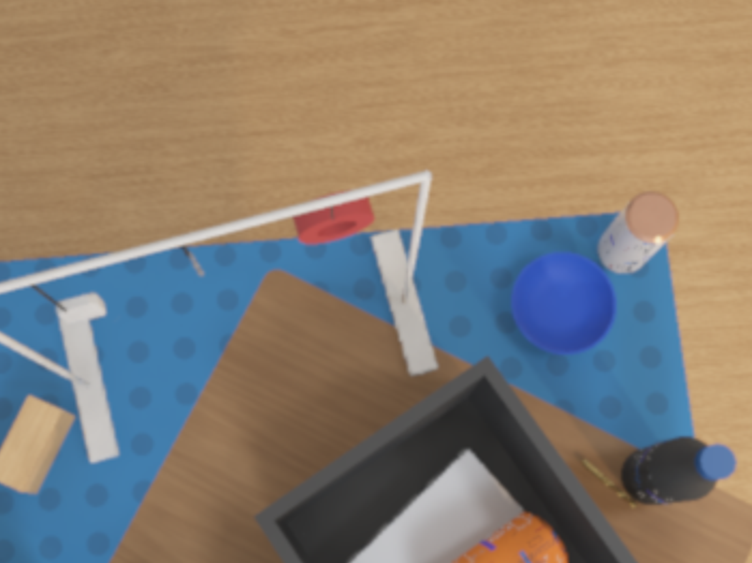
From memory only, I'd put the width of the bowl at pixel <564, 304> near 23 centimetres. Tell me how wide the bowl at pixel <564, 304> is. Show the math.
Depth ~ 118.5 cm
Opposite edges: (512, 302), (615, 302)
Apparent span = 615 - 512 = 103 px
Focal length ~ 1100 px
True span = depth * apparent span / focal length = 118.5 * 103 / 1100 = 11.1 cm
